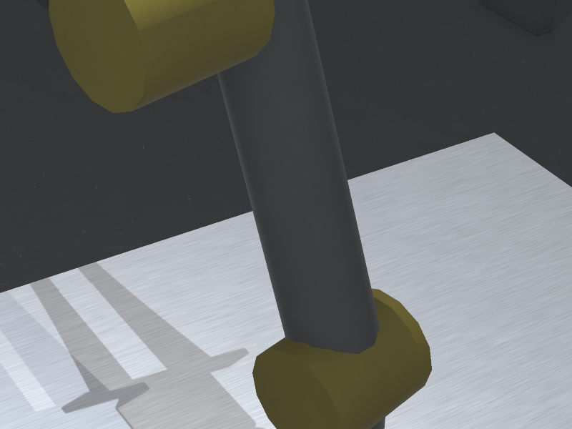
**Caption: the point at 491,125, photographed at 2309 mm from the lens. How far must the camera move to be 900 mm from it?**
1409 mm.

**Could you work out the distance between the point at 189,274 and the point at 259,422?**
171 mm.

